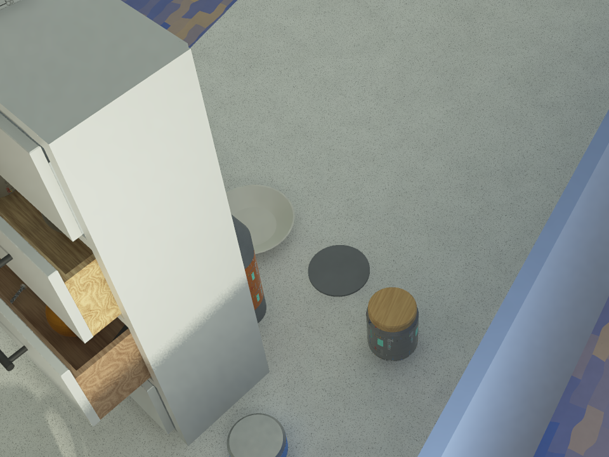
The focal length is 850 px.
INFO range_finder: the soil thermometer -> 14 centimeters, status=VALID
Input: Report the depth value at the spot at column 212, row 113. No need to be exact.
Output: ~168 centimeters
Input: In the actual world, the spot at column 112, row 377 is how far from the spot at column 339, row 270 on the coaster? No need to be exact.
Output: ~47 centimeters
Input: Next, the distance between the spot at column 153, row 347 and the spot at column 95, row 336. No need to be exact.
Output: ~17 centimeters
